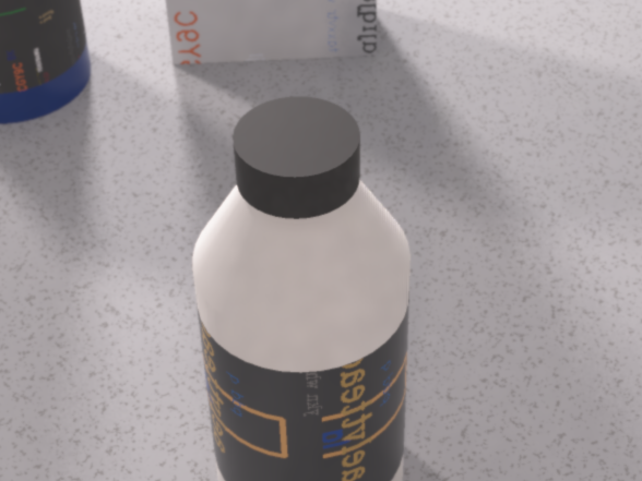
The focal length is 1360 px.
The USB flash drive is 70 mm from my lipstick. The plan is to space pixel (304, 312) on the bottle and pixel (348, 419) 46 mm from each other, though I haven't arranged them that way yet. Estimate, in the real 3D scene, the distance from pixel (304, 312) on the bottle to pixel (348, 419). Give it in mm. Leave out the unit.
41

